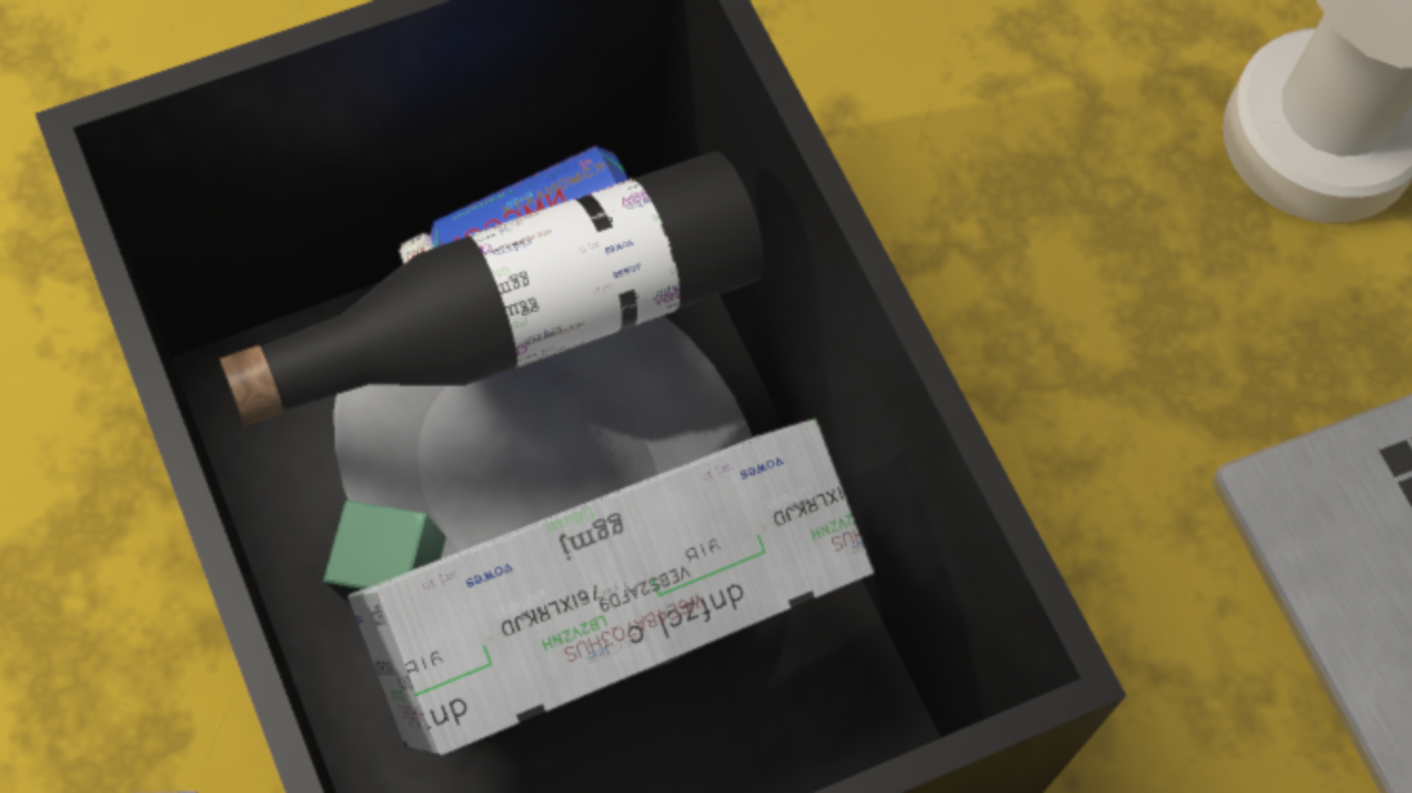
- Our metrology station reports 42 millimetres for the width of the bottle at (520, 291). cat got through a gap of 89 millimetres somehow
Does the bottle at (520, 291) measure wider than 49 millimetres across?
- no
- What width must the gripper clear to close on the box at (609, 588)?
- ~50 millimetres
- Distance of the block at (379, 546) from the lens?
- ~619 millimetres
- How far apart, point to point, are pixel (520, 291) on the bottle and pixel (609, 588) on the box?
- ~95 millimetres
